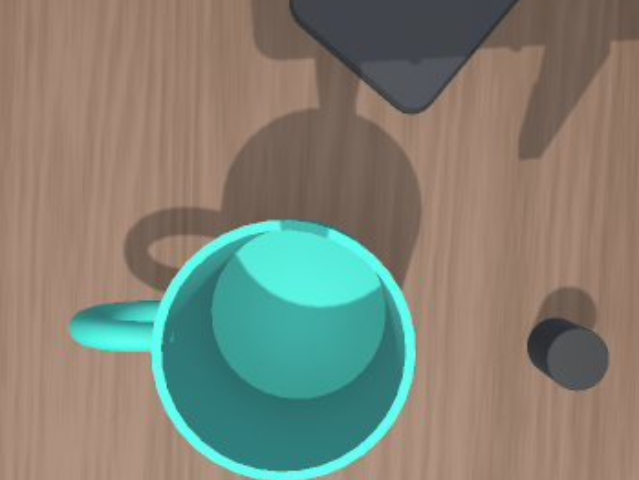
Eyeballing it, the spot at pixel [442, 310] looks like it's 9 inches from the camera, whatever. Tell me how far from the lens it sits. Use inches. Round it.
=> about 11 inches
